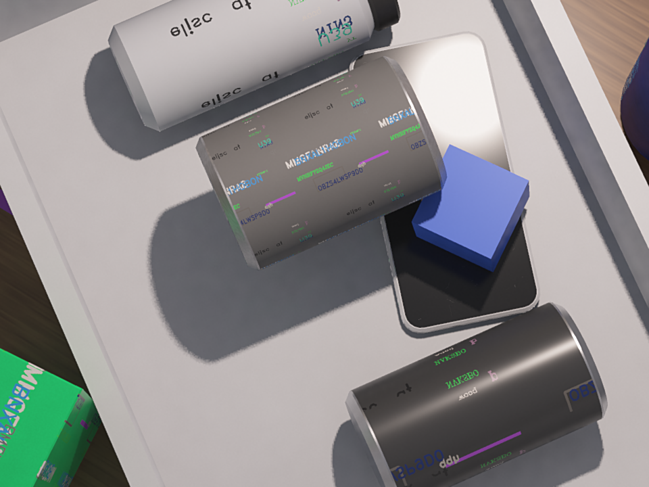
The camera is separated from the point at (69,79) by 130.1 centimeters.
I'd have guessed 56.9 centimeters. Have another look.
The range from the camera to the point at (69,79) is 130.1 centimeters.
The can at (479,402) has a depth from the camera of 120.6 centimeters.
